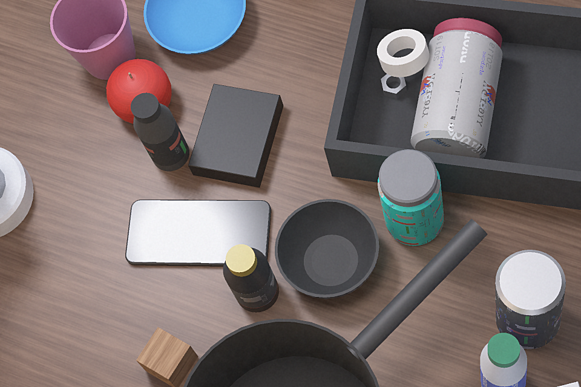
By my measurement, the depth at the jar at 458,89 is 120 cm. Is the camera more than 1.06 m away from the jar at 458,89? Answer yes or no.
Yes
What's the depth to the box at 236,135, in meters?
Roughly 1.27 m
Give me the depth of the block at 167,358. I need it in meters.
Roughly 1.18 m
